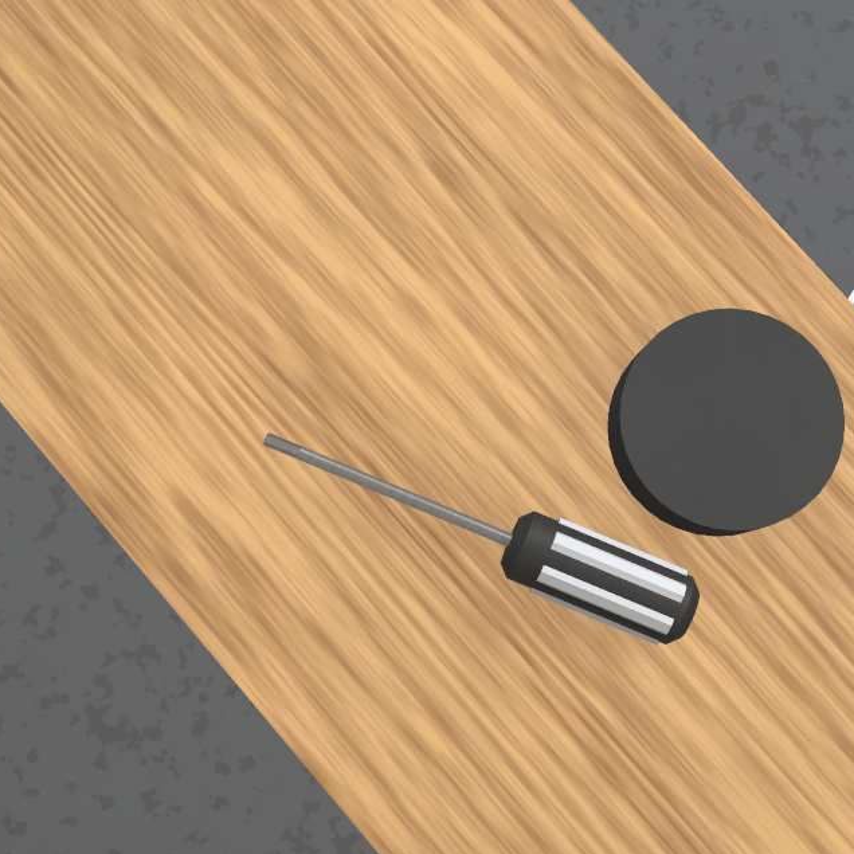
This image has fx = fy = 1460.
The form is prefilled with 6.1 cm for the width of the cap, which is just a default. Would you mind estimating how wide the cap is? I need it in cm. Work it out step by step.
Depth ≈ 39.3 cm
Endpoints: (644, 507), (808, 343)
Size in the image = √((808 − 644)² + (507 − 343)²) = 232 px
True size = depth × size in the image / focal length = 39.3 × 232 / 1460 = 6.2 cm
